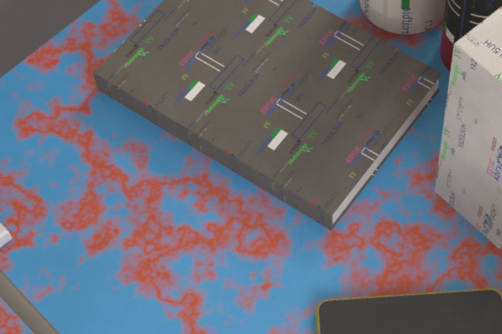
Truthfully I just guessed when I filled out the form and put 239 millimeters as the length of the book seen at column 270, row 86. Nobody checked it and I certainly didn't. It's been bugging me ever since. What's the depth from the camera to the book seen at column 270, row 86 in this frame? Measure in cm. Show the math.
Actual size ~ 23.7 cm
Edge pixels: (153, 11), (390, 154)
Apparent size = sqrt((390 - 153)**2 + (154 - 11)**2) = 277 px
Focal length ~ 1220 px
Depth = focal length * actual size / apparent size = 1220 * 23.7 / 277 = 104.4 cm
